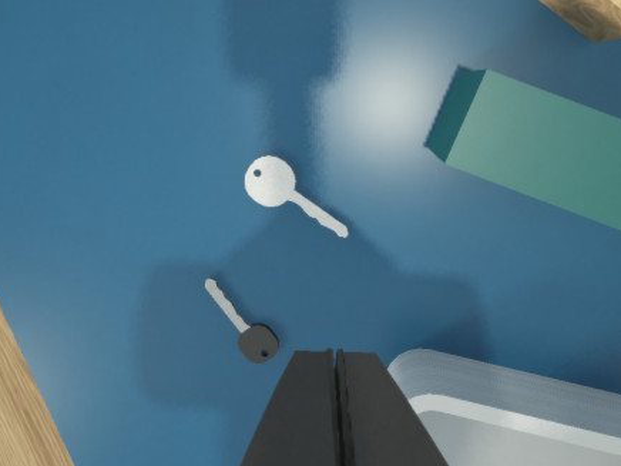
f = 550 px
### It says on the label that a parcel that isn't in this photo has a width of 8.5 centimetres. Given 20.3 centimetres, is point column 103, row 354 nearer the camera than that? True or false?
False

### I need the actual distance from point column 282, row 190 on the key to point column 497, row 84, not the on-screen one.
11.1 centimetres

